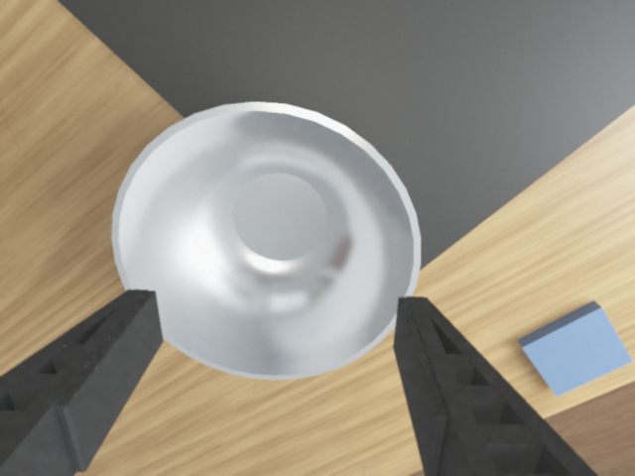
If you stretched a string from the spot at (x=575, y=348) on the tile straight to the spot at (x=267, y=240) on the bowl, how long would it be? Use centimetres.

20.4 centimetres

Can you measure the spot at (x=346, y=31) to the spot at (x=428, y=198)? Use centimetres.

9.5 centimetres

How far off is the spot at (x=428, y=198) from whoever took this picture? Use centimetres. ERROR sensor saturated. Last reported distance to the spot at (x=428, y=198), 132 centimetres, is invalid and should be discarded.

22.1 centimetres

